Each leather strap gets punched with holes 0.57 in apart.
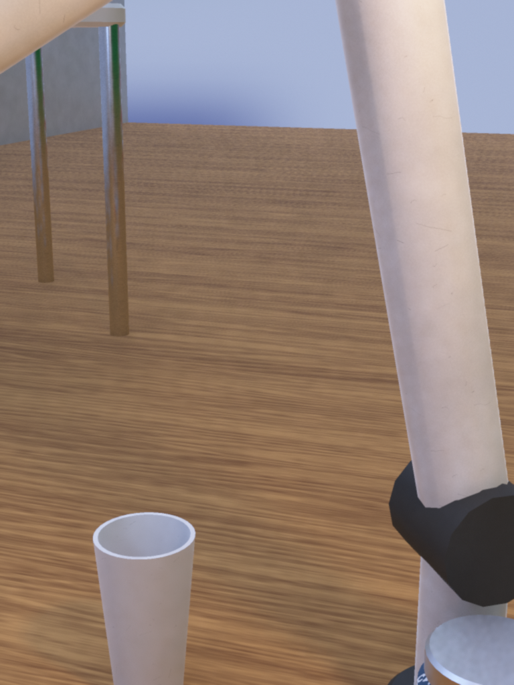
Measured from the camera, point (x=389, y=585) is 33 in away.
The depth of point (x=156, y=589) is 25 in.
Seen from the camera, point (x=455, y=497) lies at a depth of 22 in.
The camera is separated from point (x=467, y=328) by 21 in.
